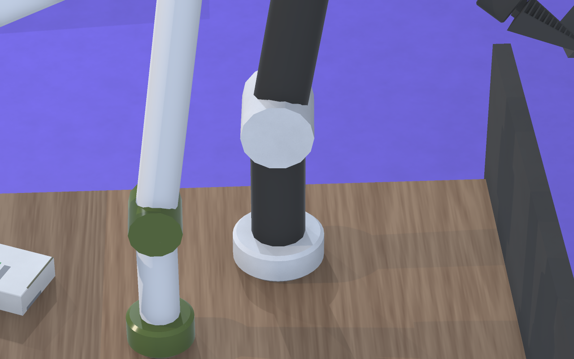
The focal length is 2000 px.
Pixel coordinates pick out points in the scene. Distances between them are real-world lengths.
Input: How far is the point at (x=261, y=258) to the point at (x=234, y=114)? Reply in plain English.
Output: Around 5.3 feet, point to point.
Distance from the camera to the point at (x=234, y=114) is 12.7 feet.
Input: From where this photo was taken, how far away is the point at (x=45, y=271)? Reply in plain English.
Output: 7.3 feet.
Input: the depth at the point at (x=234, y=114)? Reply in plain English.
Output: From what you told me, 12.7 feet.
